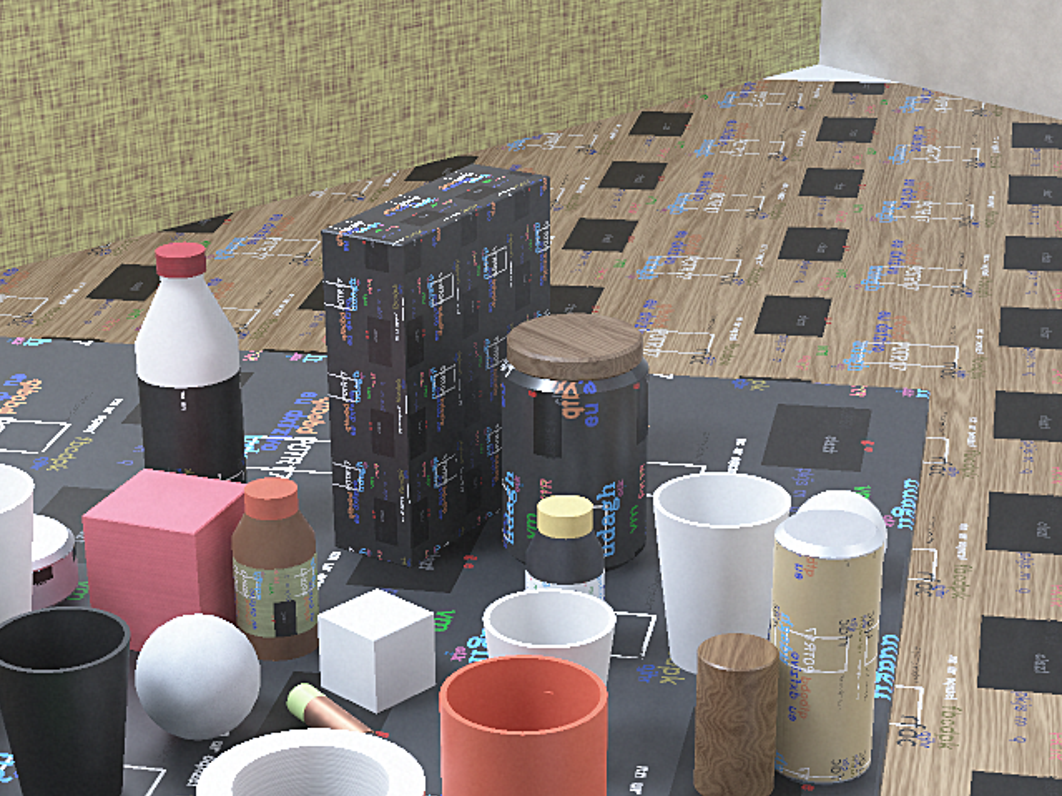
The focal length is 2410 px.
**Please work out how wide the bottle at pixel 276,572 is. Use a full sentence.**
The physical width of the bottle at pixel 276,572 comes out to 47 mm.

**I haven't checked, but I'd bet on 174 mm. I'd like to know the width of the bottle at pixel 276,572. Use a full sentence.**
Width-wise, the bottle at pixel 276,572 comes in at 47 mm.

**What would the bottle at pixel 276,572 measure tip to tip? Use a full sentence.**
The span of the bottle at pixel 276,572 along its longest direction is 104 mm.

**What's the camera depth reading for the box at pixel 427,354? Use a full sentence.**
The box at pixel 427,354 is at a depth of 1434 mm.

